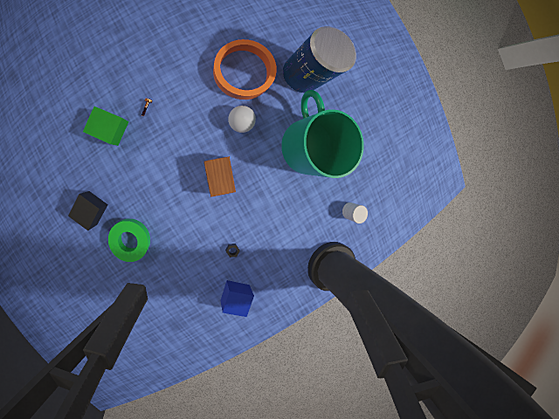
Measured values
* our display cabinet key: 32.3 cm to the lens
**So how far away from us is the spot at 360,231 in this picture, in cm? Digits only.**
48.1

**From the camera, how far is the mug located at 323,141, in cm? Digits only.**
42.5

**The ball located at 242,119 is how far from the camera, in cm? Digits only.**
34.8

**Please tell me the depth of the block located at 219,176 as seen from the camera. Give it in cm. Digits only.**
35

